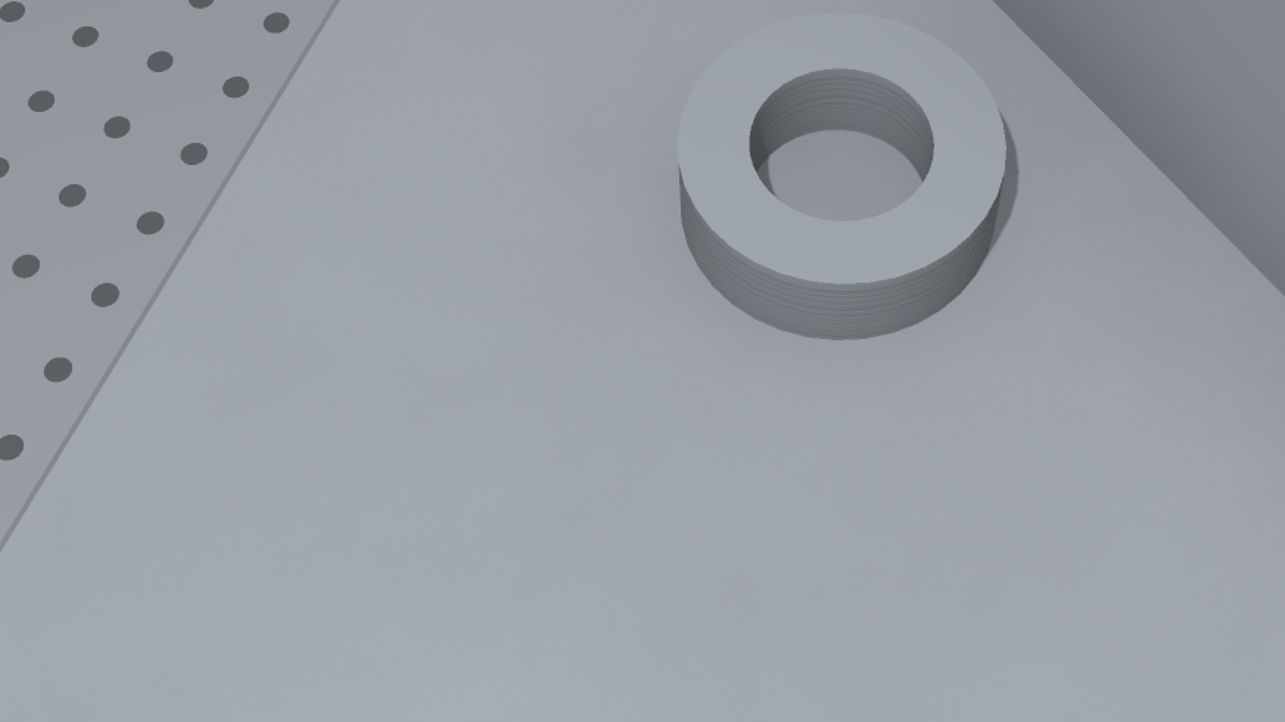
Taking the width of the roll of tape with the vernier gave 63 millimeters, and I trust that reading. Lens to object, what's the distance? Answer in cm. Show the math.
Real span = 6.3 cm (given)
Edge pixels: (680, 176), (1002, 176)
Apparent span = 1002 − 680 = 322 px
Focal length ≈ 2280 px
Distance from the camera = focal length × real span / apparent span = 2280 × 6.3 / 322 = 44.6 cm
